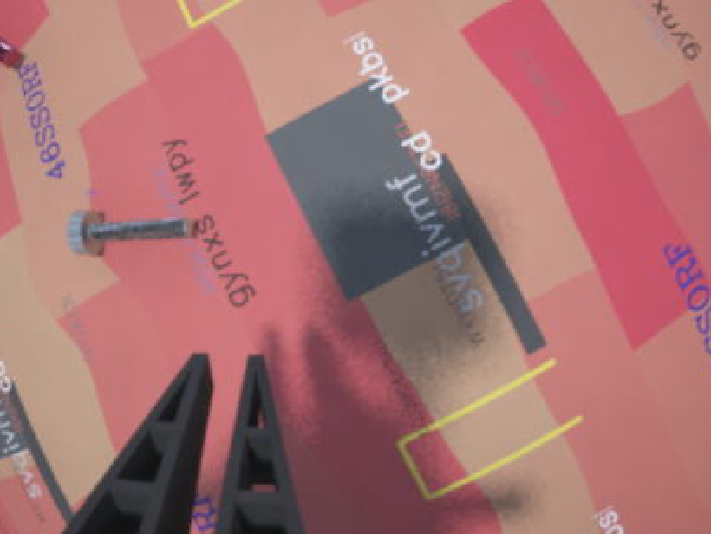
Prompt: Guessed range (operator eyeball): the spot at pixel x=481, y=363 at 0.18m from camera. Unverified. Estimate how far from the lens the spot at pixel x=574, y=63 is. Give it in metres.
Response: 0.14m

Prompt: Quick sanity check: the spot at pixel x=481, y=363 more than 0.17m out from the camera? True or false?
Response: false

